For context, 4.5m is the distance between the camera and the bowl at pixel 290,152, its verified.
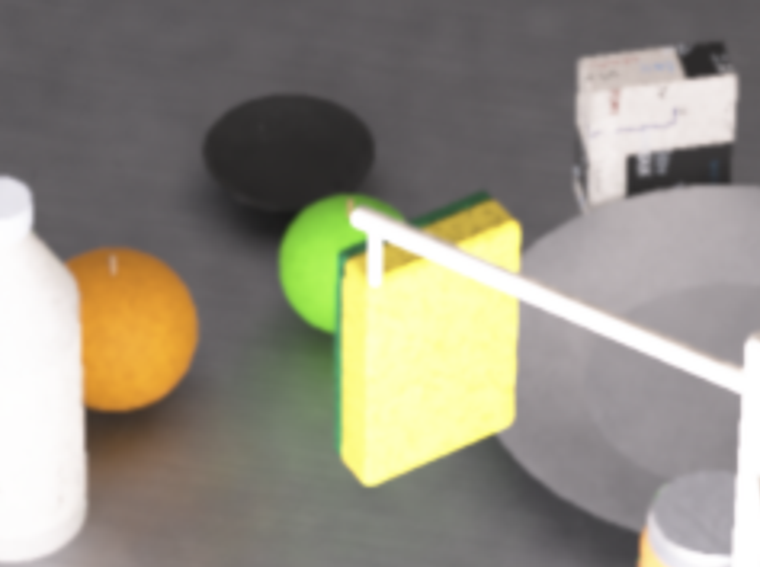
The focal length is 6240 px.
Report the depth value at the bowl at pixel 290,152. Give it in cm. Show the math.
Depth = 450.0 cm, as given
So the depth is 450.0 cm.
